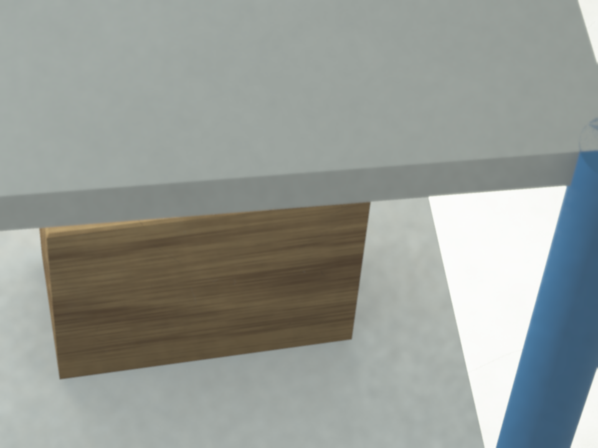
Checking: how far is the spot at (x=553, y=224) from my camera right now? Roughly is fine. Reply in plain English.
About 1.08 m.
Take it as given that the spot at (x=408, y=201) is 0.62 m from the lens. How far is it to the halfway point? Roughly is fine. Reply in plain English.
It works out to 0.31 m.
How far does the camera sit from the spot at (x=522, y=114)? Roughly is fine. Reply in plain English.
0.41 m from the camera.
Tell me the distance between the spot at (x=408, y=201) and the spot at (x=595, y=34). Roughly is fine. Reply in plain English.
It comes to 0.58 m.
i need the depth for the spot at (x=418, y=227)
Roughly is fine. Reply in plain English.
The depth is 0.61 m.
